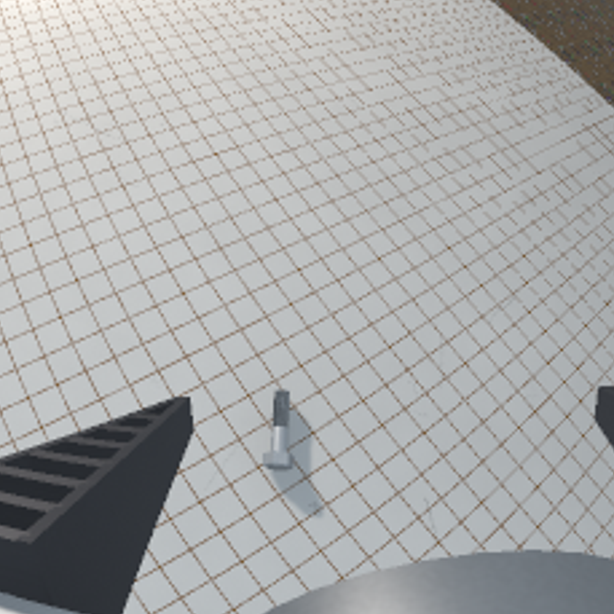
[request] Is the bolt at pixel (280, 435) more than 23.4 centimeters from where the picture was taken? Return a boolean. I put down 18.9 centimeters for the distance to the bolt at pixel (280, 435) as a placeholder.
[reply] false
